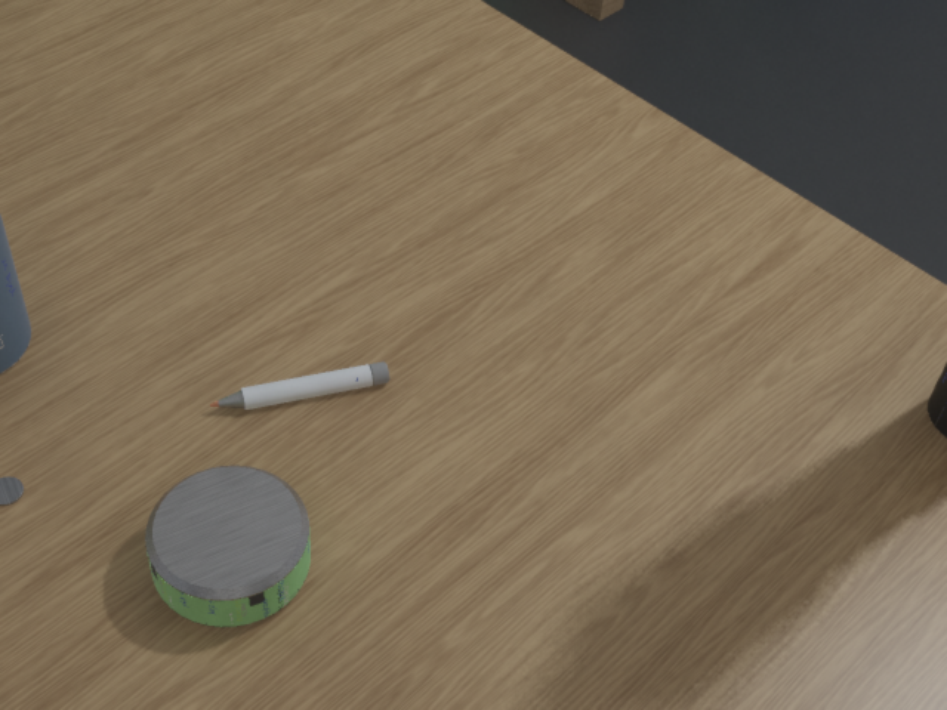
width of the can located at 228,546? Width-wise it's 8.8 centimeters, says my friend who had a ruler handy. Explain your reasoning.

Physical size = 8.8 cm (given)
No estimate is needed, so the answer is 8.8 cm.
